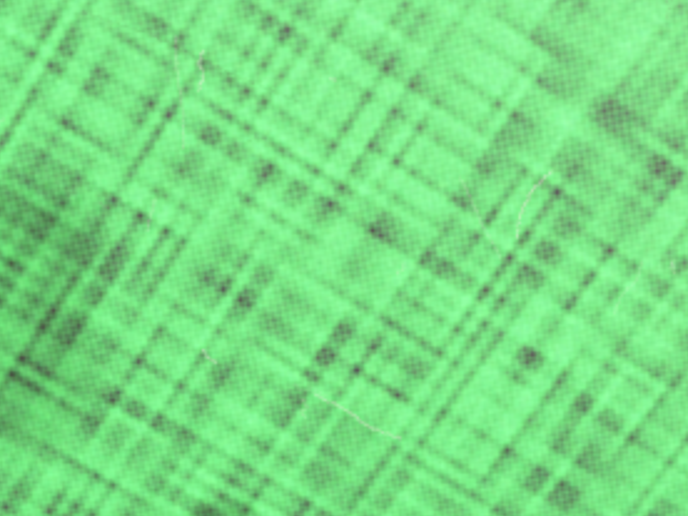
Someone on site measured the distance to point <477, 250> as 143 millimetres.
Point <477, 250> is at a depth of 143 millimetres.
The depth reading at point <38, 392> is 143 millimetres.
